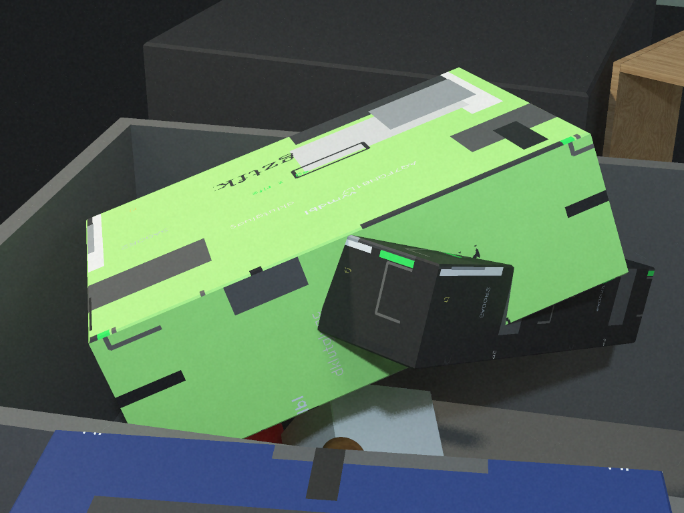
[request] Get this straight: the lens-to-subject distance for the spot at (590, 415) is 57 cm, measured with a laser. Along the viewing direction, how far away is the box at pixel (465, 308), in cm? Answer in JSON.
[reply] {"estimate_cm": 35}
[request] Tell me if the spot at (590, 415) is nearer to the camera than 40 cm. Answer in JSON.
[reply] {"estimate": false}
